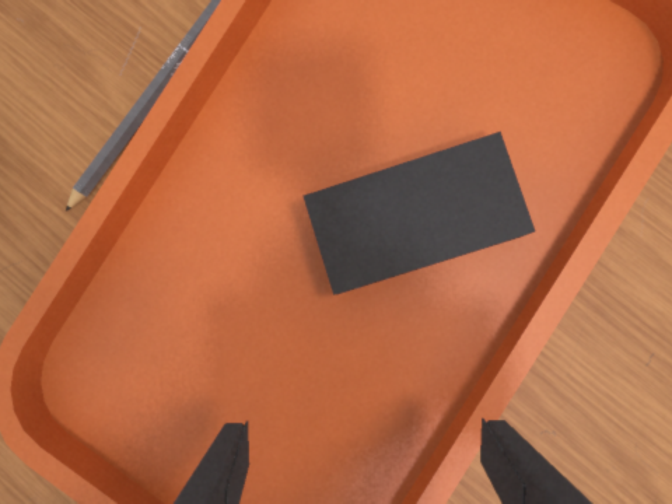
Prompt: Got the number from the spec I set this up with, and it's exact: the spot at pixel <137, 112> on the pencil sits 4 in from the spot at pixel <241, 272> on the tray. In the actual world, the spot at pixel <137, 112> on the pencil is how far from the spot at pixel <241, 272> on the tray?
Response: 4 in

